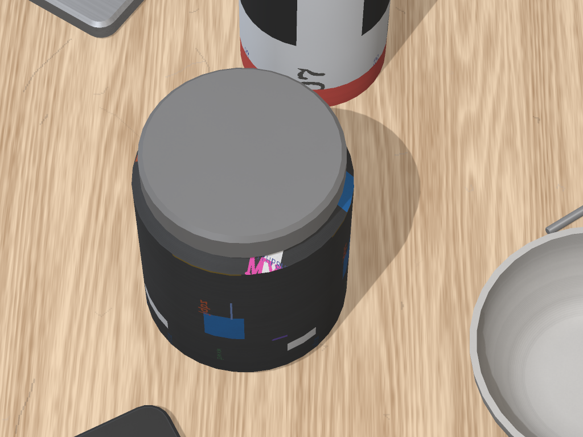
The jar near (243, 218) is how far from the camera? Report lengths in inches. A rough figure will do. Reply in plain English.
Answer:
27 inches or so.
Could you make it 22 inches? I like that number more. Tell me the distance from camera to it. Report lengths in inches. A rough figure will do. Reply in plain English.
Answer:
It's 27 inches away.
